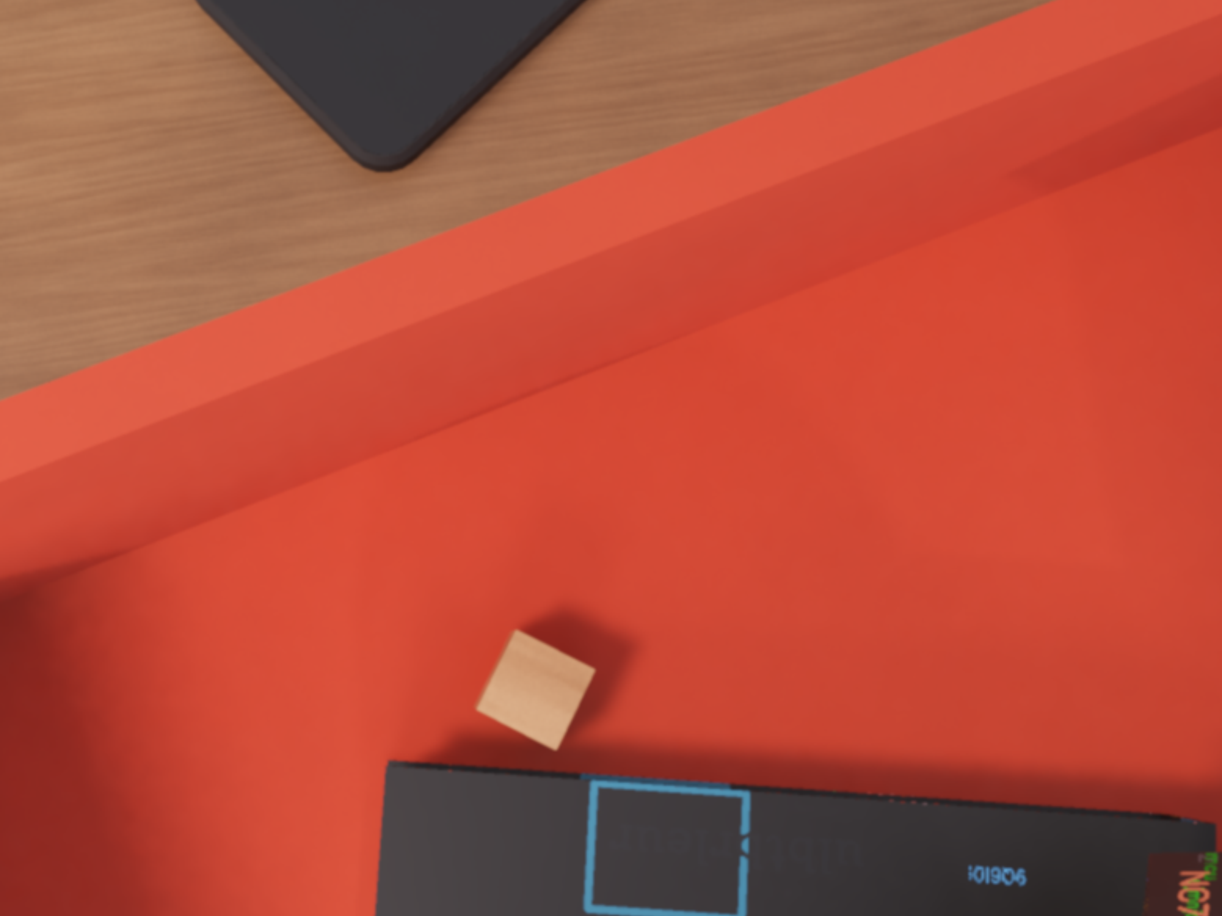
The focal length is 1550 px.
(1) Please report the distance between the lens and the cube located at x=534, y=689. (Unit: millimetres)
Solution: 312 millimeters
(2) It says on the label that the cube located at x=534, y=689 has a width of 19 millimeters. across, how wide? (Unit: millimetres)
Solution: 19 millimeters
